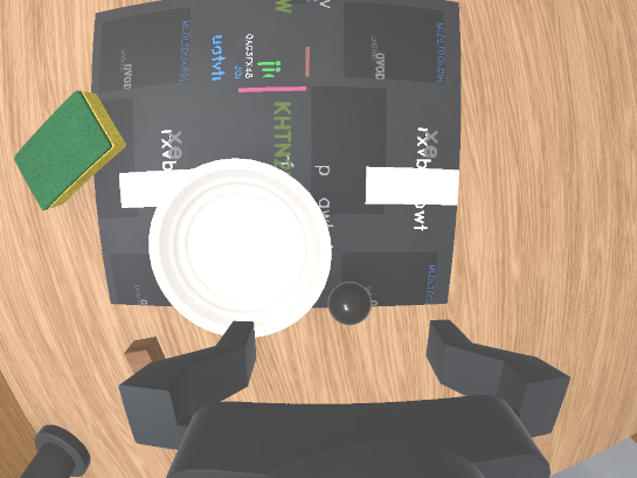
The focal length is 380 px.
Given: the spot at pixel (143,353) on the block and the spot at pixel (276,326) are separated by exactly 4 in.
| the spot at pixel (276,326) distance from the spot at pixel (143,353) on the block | 4 in |
